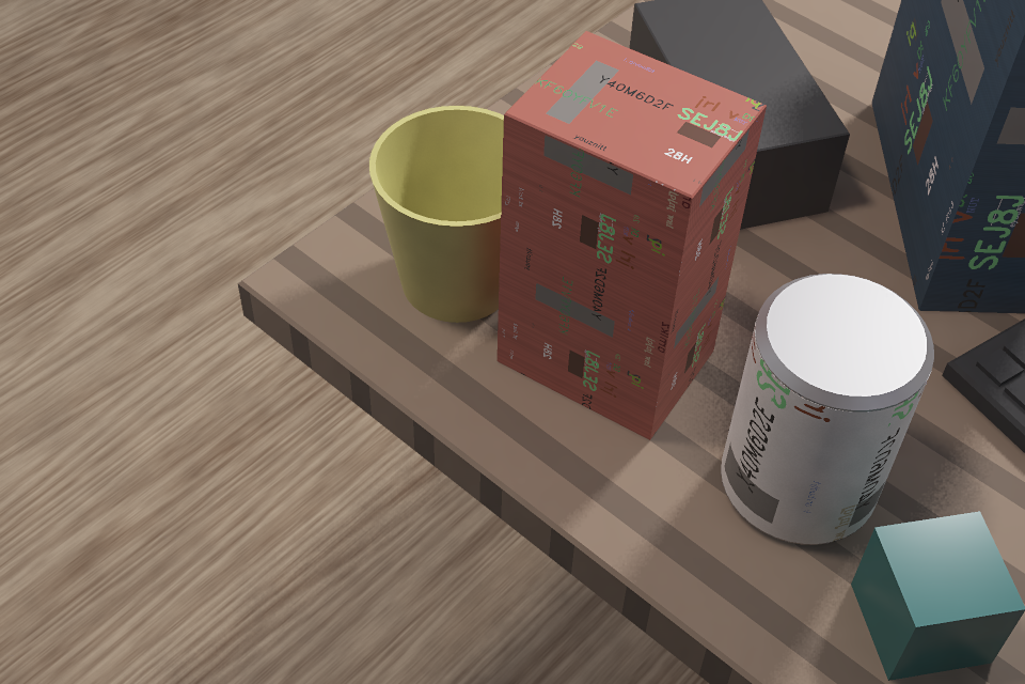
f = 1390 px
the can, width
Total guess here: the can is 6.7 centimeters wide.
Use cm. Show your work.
Distance from the camera ≈ 59.0 cm
Endpoints: (741, 382), (903, 436)
Span in the image = √((903 − 741)² + (436 − 382)²) = 171 px
Real span = distance from the camera × span in the image / focal length = 59.0 × 171 / 1390 = 7.3 cm
